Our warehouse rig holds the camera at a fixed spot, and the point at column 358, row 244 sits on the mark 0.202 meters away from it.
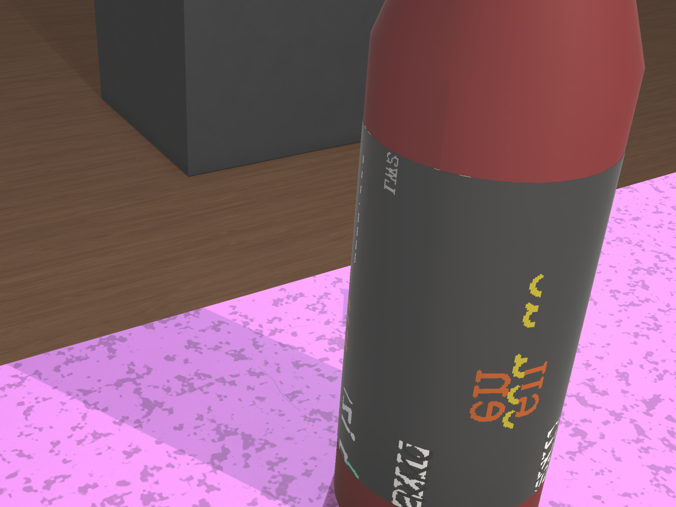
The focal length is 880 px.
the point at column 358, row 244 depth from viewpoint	0.202 meters.
